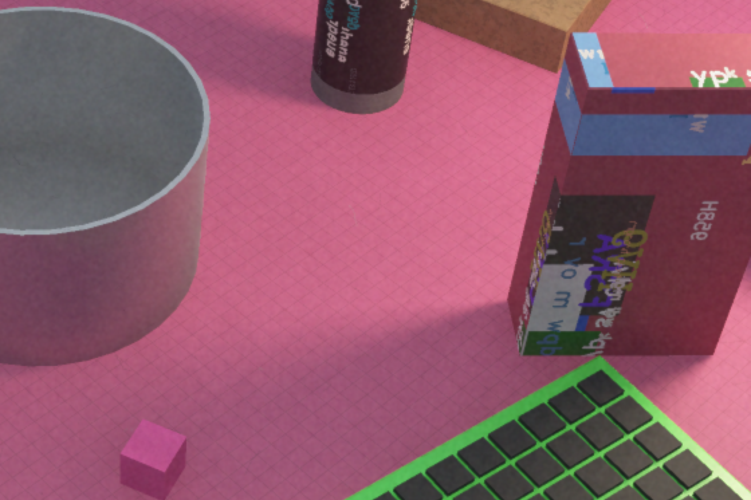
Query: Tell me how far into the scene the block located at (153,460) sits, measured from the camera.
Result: about 0.75 metres
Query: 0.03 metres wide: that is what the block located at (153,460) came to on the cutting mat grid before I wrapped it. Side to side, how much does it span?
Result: 0.03 metres
